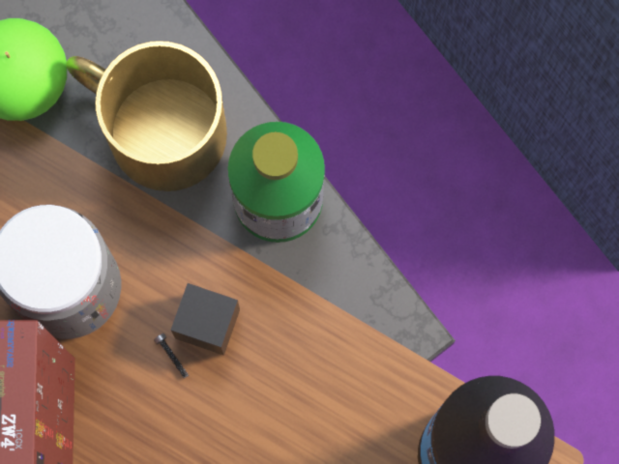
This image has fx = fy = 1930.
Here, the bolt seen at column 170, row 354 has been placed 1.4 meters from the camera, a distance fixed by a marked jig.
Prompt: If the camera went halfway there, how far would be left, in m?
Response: 0.7 meters

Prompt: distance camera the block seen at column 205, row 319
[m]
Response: approx. 1.4 meters

